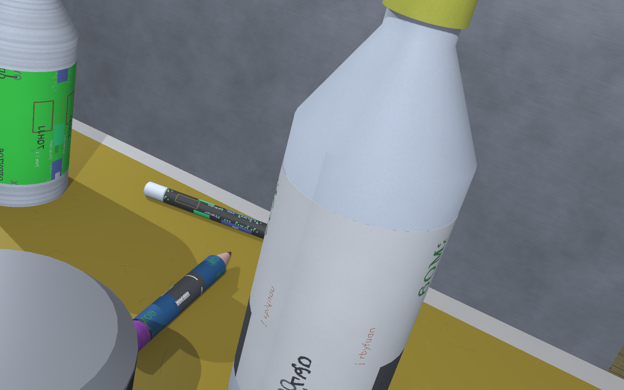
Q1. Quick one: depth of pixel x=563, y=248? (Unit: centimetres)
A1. 70.3 cm

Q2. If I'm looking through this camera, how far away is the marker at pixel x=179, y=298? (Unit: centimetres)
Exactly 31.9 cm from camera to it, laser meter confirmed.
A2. 31.9 cm

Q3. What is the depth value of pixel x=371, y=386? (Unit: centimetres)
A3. 25.6 cm

